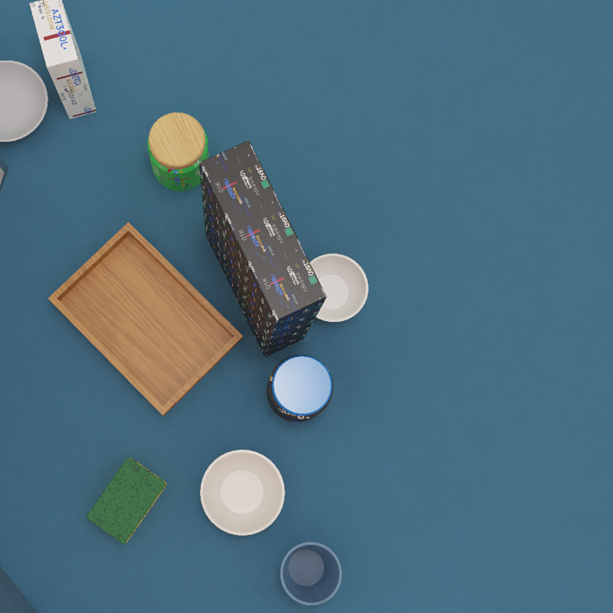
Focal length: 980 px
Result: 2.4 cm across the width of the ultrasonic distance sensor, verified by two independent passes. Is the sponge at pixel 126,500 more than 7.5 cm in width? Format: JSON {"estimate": false}
